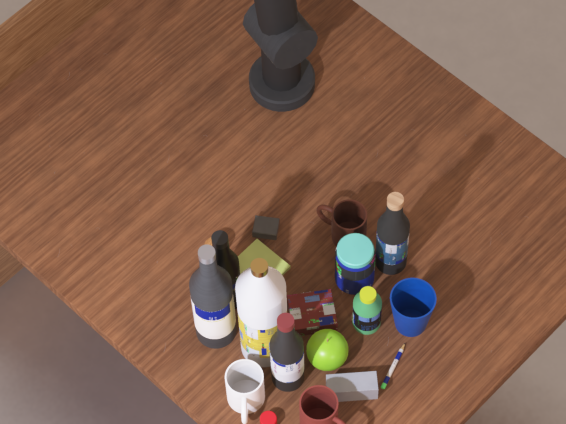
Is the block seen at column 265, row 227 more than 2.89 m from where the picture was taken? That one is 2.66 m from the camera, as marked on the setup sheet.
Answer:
No
